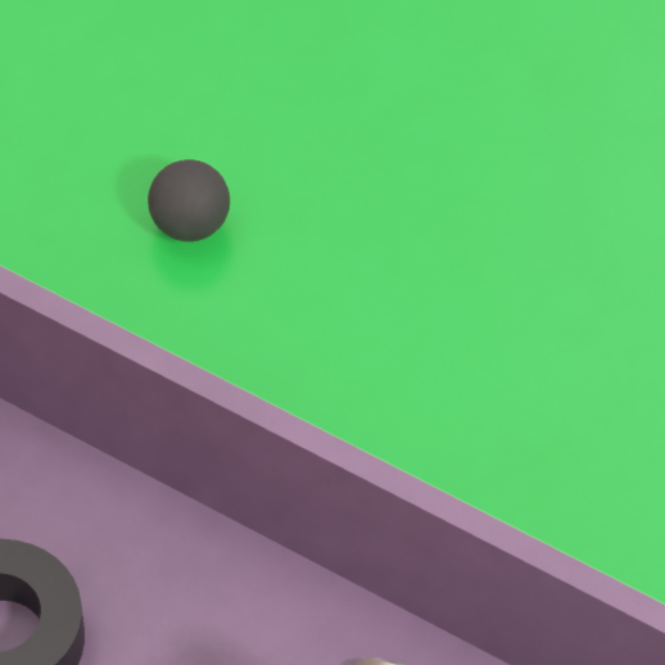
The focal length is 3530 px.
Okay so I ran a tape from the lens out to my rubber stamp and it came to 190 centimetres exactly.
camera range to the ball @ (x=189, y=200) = 132.9 centimetres
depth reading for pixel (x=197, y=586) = 126.2 centimetres
